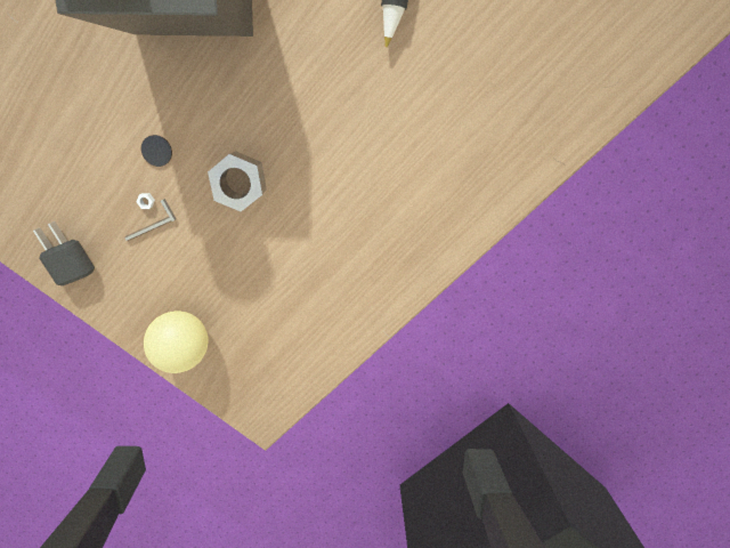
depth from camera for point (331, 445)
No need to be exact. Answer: Approximately 158 cm.
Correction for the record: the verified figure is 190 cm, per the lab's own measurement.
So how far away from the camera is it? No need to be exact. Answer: It's 190 cm.
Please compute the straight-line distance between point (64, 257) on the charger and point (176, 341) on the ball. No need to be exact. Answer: I get 12 cm.
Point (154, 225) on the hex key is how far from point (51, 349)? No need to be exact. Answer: 174 cm
